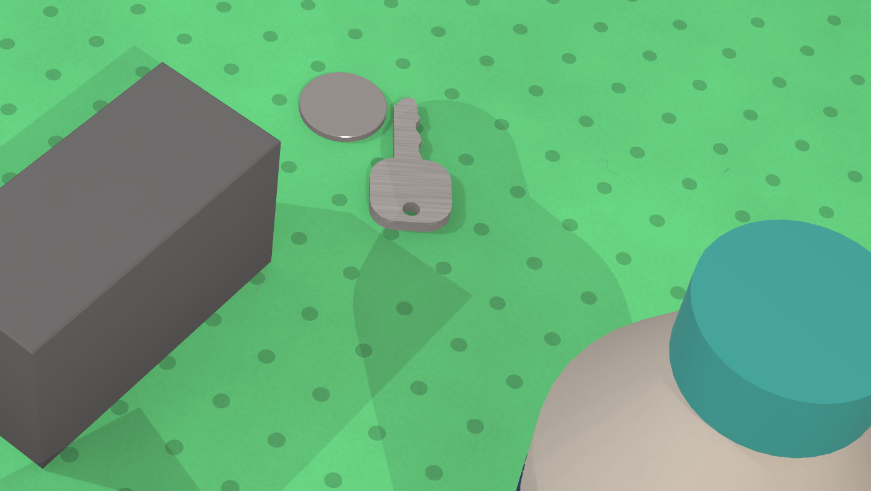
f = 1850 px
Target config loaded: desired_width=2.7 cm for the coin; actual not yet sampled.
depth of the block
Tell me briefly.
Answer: 35.4 cm or so.
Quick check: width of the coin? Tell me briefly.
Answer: About 2.1 cm across.
